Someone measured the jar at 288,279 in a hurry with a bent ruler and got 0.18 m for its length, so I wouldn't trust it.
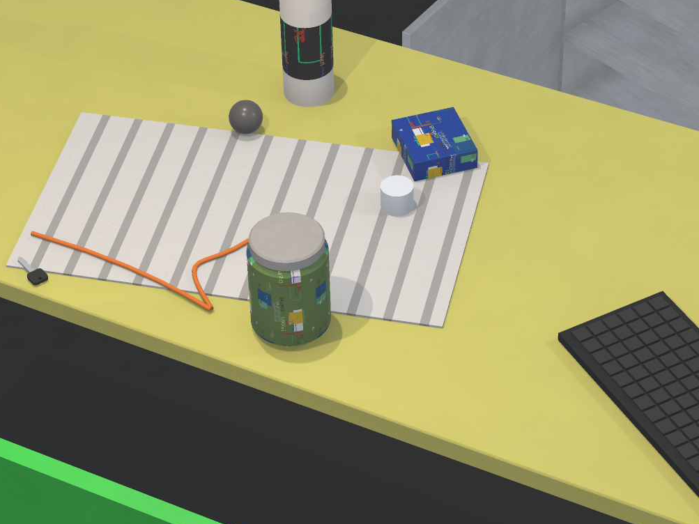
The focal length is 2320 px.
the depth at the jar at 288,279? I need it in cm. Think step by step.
Real size ≈ 14.0 cm
Opposite edges: (285, 212), (291, 345)
Size in the image = √((291 − 285)² + (345 − 212)²) = 133 px
Distance from the camera = focal length × real size / size in the image = 2320 × 14.0 / 133 = 244.2 cm
